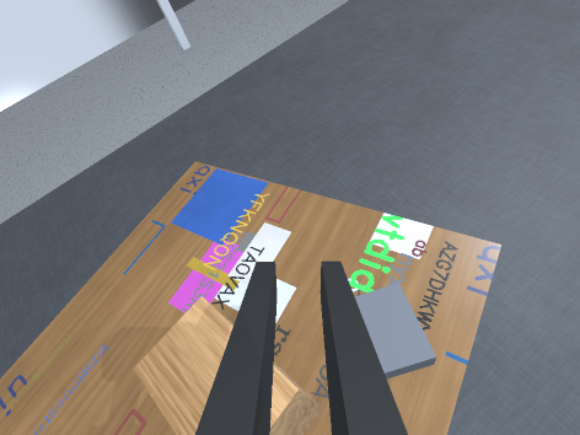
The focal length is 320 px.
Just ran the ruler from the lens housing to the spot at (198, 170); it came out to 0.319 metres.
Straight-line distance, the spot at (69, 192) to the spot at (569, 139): 0.459 metres.
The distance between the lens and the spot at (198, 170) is 0.319 metres.
